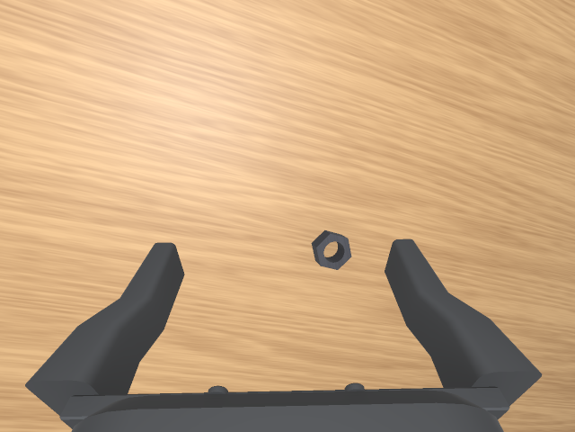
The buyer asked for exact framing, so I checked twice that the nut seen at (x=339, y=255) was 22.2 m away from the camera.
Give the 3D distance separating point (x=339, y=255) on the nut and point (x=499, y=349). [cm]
14.1 centimeters
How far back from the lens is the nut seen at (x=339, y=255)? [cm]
Roughly 22.2 centimeters. The 22.2 m figure must have the wrong number or unit.
